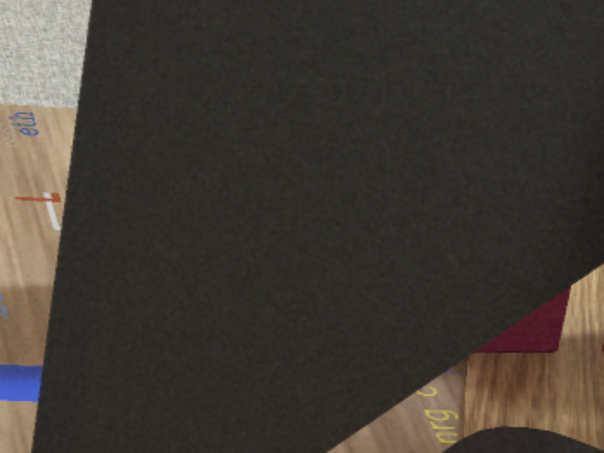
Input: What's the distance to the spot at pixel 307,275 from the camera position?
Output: About 20.8 inches
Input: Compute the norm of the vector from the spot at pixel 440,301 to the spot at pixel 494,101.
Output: About 1.6 inches
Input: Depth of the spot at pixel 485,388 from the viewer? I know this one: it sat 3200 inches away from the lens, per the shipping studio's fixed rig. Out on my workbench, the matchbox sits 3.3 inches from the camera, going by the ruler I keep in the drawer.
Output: It looks closer to 36.4 inches, so I'd double-check that 3200 inches.
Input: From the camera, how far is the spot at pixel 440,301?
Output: About 23.1 inches
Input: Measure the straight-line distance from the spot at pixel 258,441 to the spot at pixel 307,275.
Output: About 1.2 inches
